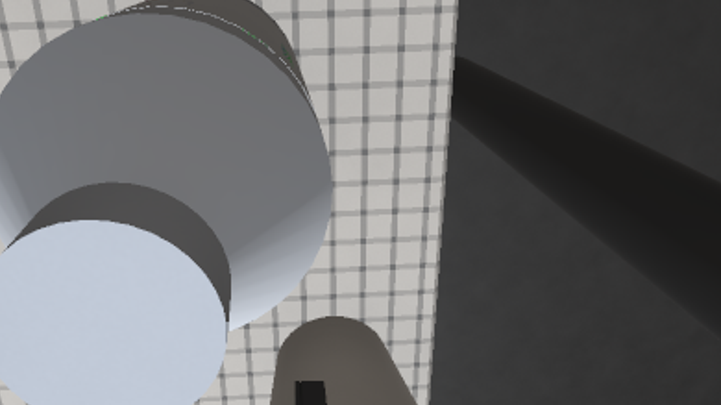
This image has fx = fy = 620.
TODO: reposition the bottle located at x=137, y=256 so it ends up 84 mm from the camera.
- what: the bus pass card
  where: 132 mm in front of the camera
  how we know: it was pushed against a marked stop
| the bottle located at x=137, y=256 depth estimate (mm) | 69 |
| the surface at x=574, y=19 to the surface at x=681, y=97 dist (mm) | 254 |
